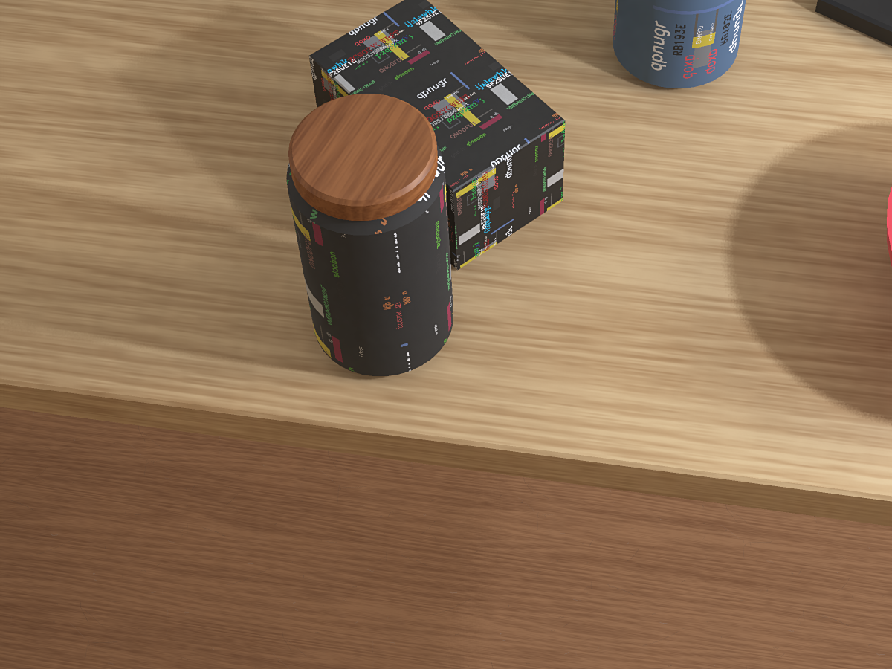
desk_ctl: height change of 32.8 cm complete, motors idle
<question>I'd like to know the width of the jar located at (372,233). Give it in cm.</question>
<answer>7.5</answer>
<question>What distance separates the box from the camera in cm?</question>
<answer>88.3</answer>
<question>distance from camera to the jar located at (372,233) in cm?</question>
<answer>76.3</answer>
